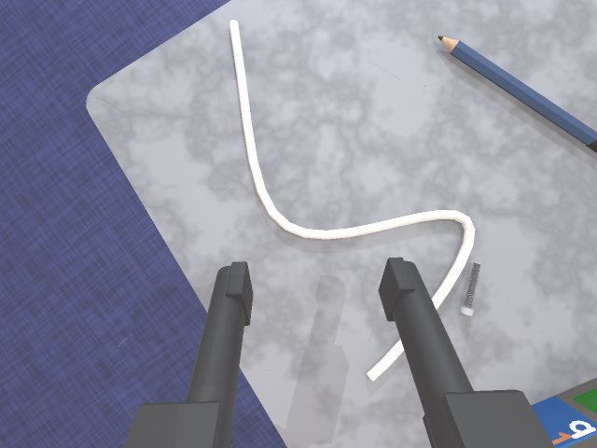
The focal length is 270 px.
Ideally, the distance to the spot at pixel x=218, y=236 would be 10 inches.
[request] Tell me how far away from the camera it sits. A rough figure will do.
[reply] 8 inches
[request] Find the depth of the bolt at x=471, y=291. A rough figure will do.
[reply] 7 inches
